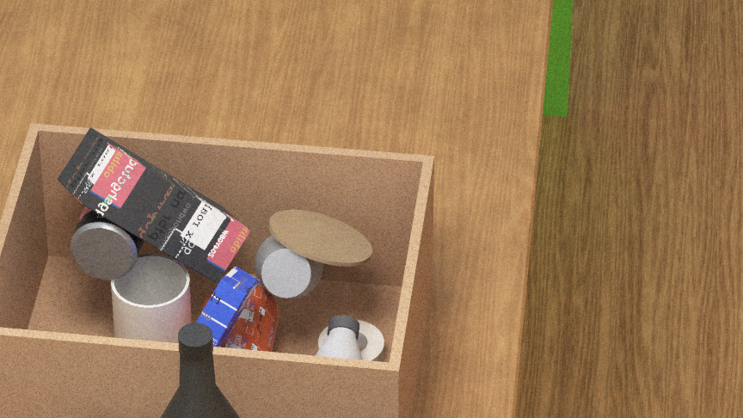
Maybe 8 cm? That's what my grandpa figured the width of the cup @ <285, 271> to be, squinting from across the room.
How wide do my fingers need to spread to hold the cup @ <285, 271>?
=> 6 cm
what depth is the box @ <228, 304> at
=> I'd estimate 314 cm.
